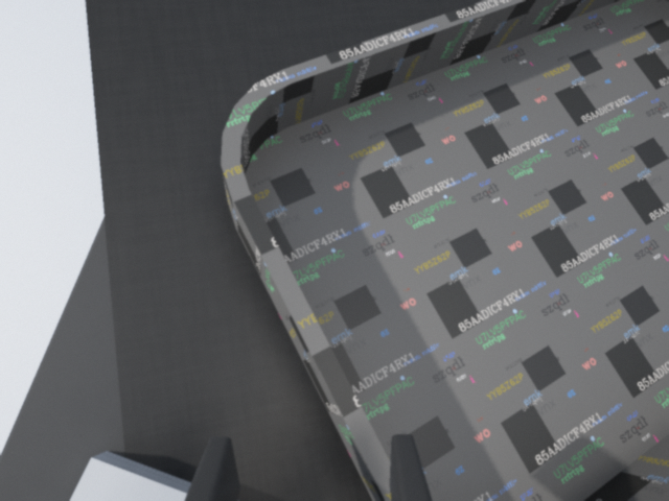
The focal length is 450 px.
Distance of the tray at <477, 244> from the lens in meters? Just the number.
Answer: 0.211
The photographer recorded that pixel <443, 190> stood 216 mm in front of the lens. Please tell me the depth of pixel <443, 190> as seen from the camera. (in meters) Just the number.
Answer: 0.216
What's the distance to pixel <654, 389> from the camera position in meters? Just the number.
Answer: 0.204
